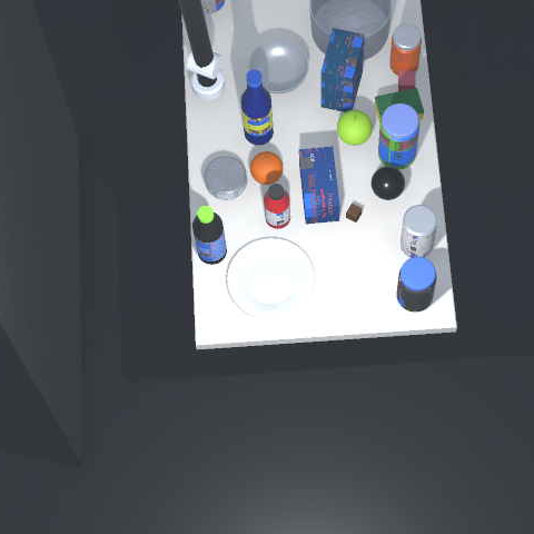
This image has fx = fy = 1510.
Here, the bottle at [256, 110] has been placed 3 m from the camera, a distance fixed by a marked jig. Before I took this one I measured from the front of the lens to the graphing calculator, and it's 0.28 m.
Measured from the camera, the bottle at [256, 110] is 3 m away.
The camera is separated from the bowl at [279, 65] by 3.2 m.
